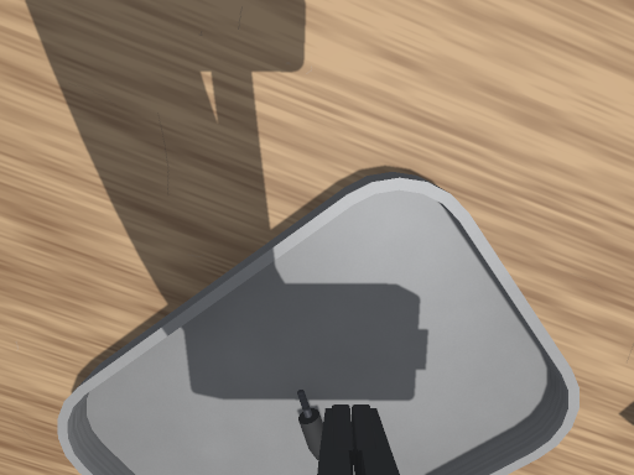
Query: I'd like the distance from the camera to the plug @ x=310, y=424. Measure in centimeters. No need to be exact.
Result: around 19 cm
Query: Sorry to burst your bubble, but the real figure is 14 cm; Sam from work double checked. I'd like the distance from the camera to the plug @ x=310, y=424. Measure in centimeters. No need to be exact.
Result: 14 cm
